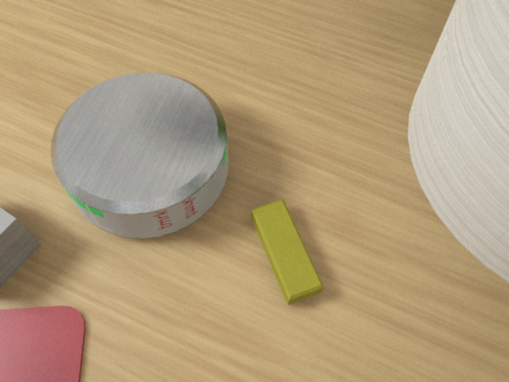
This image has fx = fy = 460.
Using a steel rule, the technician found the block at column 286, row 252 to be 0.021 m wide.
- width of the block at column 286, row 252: 0.021 m
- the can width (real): 0.095 m
